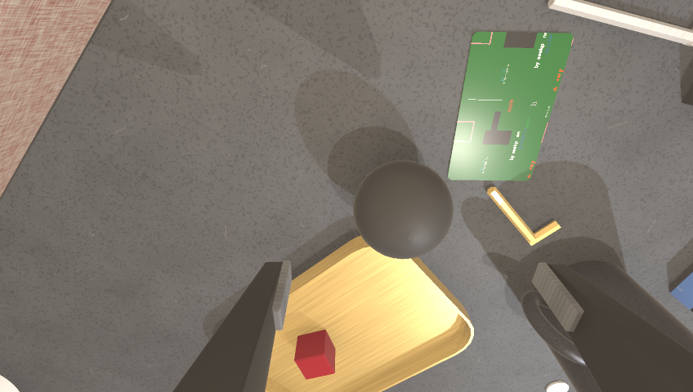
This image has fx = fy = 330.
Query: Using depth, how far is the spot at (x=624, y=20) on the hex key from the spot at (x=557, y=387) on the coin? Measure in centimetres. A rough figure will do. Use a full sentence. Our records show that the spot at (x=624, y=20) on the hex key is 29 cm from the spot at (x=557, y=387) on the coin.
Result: Going straight from the spot at (x=624, y=20) on the hex key to the spot at (x=557, y=387) on the coin covers 29 cm.
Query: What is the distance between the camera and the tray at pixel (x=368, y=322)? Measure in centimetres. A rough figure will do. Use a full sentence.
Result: Relative to the camera, the tray at pixel (x=368, y=322) sits at a depth of 25 cm.
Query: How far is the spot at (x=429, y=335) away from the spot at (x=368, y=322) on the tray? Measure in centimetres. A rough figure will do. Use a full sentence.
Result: The straight-line distance between the spot at (x=368, y=322) on the tray and the spot at (x=429, y=335) is 5 cm.
